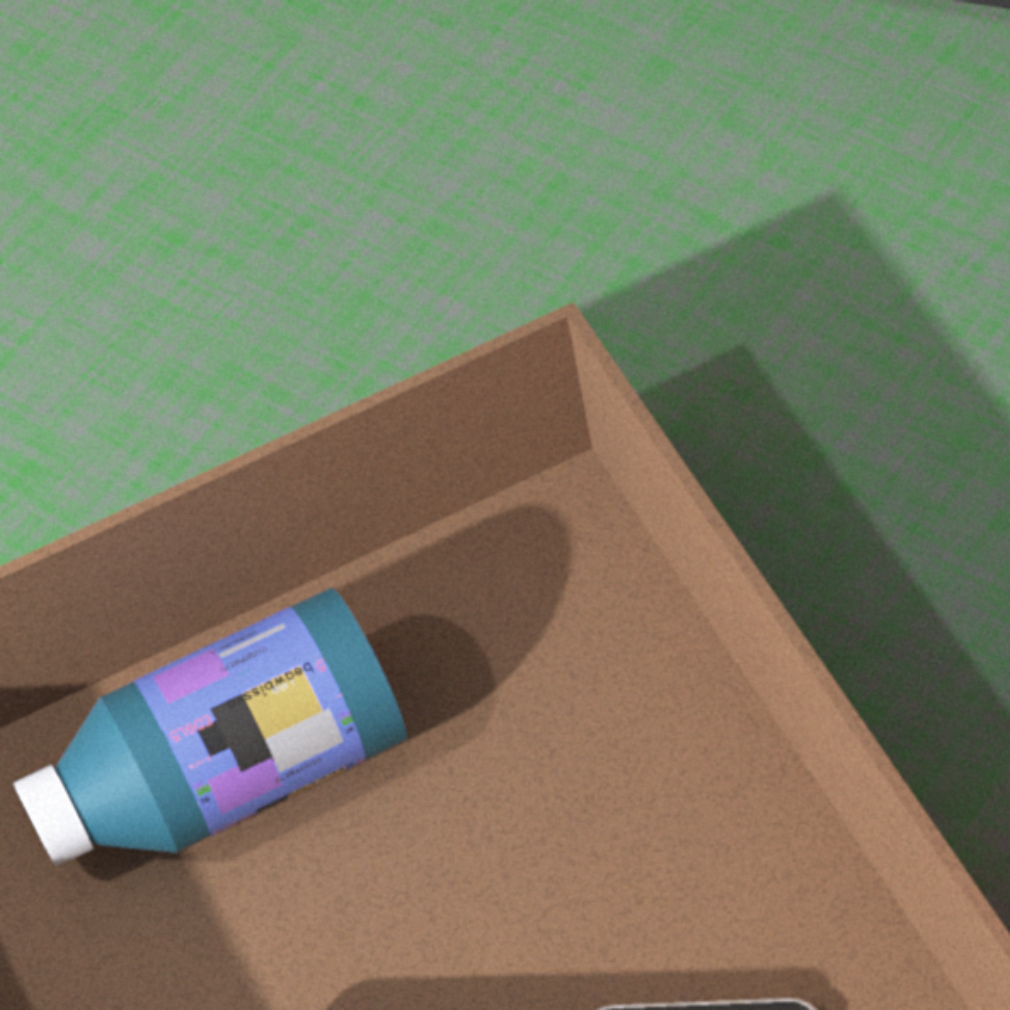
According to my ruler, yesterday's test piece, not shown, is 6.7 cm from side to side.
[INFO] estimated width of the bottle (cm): 5.5
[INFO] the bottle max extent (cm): 11.9
